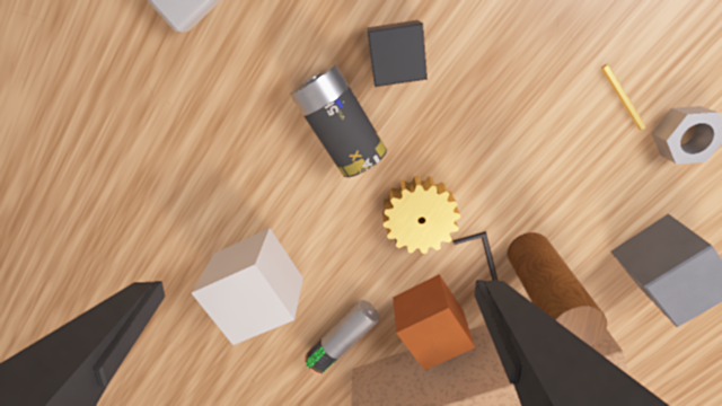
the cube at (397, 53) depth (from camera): 24.6 centimeters
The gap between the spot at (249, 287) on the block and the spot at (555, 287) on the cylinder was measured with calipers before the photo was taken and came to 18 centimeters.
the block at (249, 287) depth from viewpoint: 27.5 centimeters
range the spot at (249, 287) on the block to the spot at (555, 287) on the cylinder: 18 centimeters
